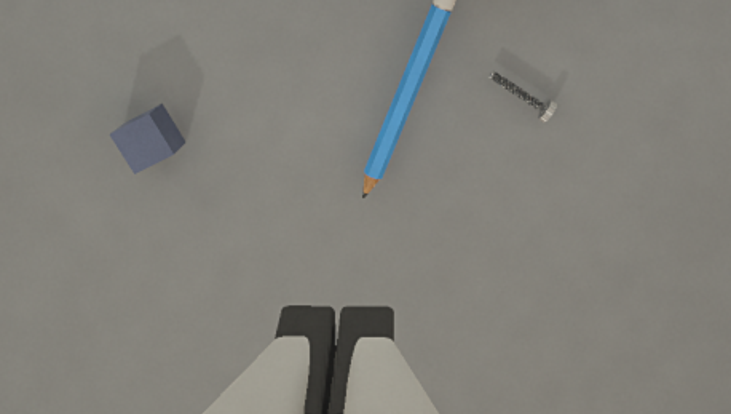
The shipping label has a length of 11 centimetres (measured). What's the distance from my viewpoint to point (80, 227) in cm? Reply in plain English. The scene depth at point (80, 227) is 38.9 centimetres.
